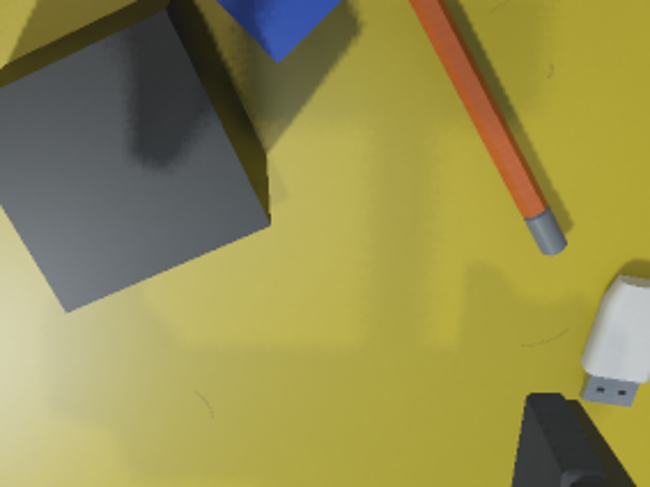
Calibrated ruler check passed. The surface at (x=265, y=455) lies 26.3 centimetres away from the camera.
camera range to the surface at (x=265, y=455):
26.3 centimetres
